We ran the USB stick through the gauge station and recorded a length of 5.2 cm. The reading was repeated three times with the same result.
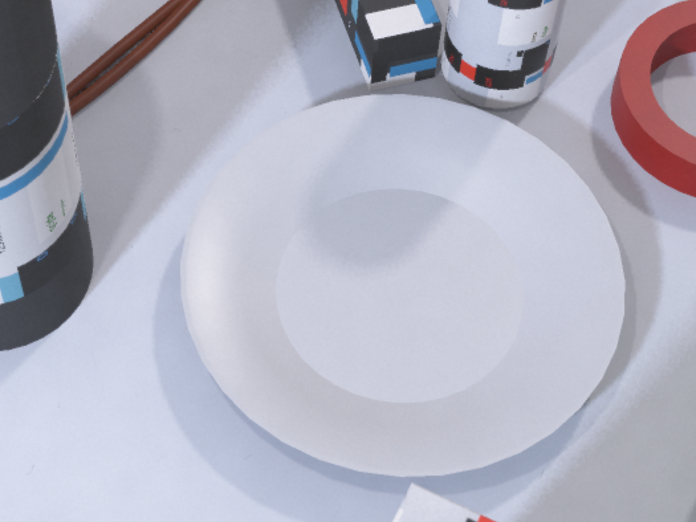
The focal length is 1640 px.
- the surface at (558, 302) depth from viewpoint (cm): 72.5
